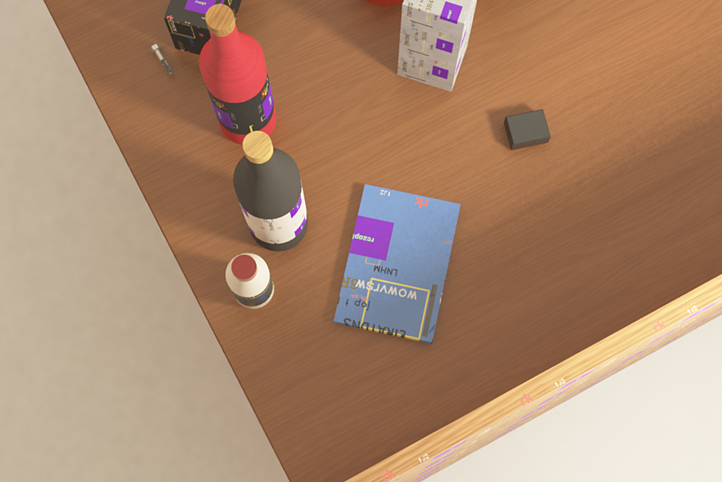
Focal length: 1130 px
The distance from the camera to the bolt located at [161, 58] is 1.51 m.
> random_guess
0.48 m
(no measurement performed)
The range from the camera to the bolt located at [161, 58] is 1.51 m.
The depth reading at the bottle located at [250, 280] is 1.33 m.
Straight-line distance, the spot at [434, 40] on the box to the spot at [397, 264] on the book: 0.28 m.
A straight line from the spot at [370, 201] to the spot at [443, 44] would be 0.22 m long.
